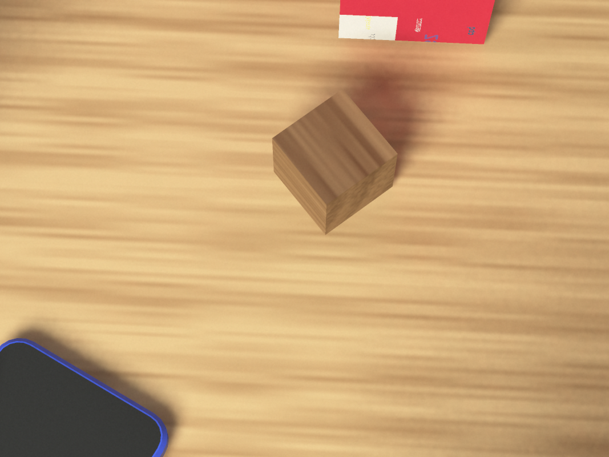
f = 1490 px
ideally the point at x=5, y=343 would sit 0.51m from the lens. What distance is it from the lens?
Roughly 0.518m.
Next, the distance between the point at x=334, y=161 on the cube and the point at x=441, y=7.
Roughly 0.073m.
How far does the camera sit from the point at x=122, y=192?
Roughly 0.545m.
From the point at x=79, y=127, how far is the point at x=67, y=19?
Roughly 0.046m.
